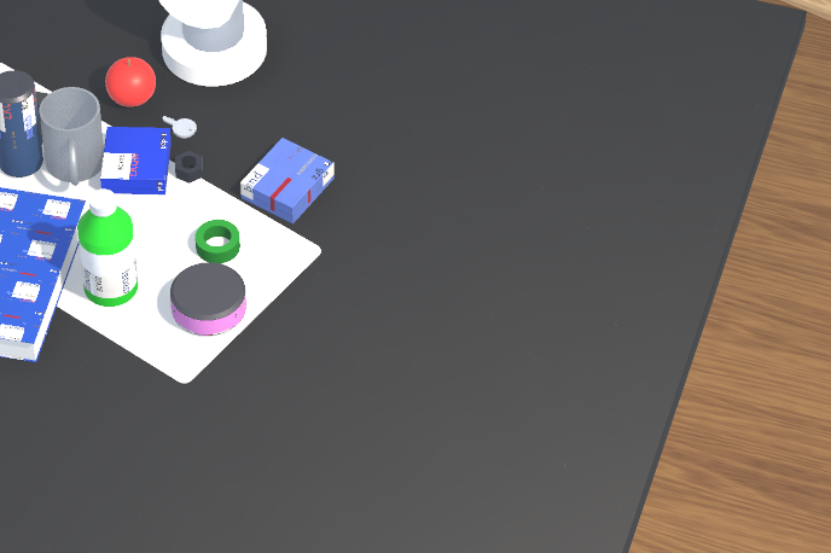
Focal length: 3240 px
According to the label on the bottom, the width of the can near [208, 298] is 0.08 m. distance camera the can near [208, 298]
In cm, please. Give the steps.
True size = 8.0 cm (your figure)
Edges: (170, 298), (245, 298)
Size in pixels = 245 − 170 = 75 px
Distance from the camera = focal length × true size ÷ size in pixels = 3240 × 8.0 ÷ 75 = 345.6 cm
